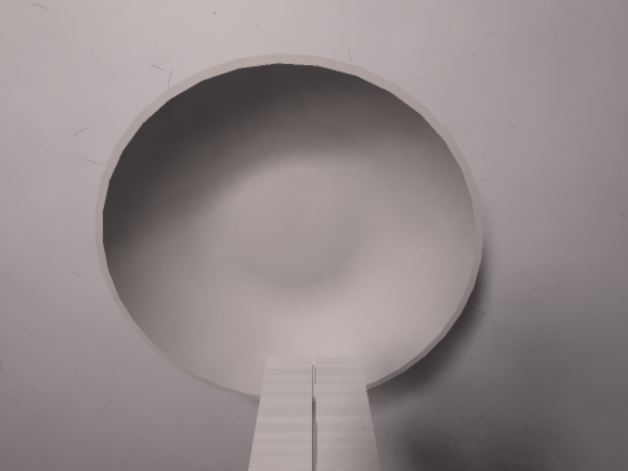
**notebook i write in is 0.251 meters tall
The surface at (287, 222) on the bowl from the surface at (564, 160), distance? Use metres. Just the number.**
0.137

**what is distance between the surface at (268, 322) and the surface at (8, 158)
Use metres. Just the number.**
0.148

